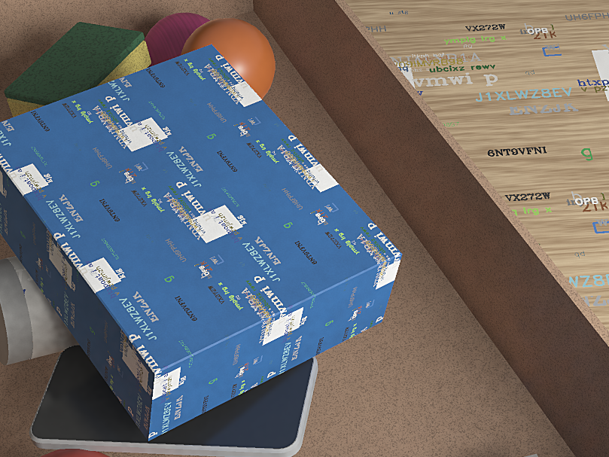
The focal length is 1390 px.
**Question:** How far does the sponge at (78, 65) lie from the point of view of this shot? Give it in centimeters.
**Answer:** about 95.9 cm

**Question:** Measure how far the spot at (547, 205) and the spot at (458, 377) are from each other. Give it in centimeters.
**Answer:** about 17.2 cm

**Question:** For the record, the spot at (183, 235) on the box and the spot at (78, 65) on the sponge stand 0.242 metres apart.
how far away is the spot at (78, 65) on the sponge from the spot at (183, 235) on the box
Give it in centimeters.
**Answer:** 24.2 cm

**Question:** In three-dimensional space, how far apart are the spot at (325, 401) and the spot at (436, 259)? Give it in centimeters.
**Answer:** about 13.9 cm

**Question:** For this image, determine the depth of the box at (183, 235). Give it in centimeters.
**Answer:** about 76.5 cm

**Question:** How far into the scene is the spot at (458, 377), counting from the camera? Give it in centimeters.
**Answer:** about 89.9 cm

